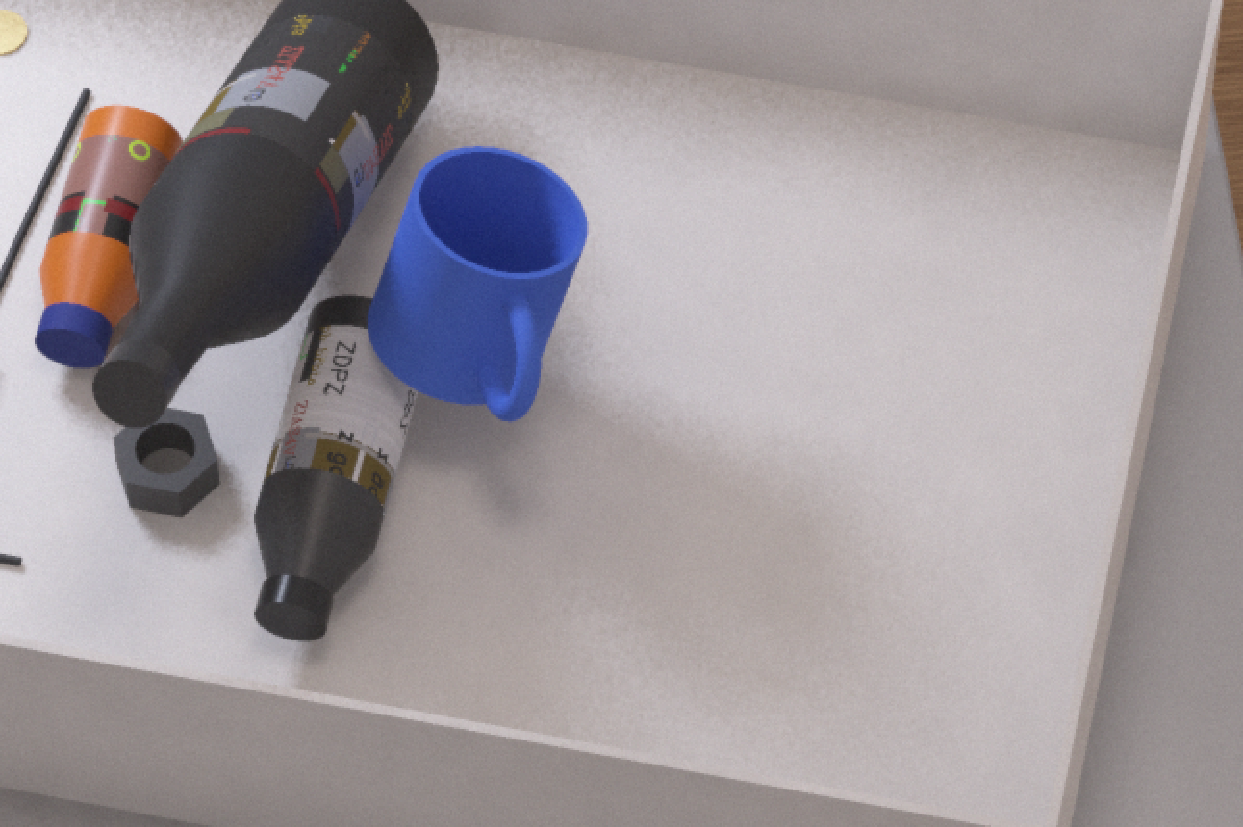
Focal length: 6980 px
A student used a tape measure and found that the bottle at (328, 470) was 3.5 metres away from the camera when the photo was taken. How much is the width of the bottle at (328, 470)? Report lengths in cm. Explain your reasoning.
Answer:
Distance from the camera = 350.0 cm, as given
Endpoints: (272, 453), (391, 485)
Span in pixels = √((391 - 272)² + (485 - 453)²) = 123 px
True span = distance from the camera × span in pixels / focal length = 350.0 × 123 / 6980 = 6.2 cm
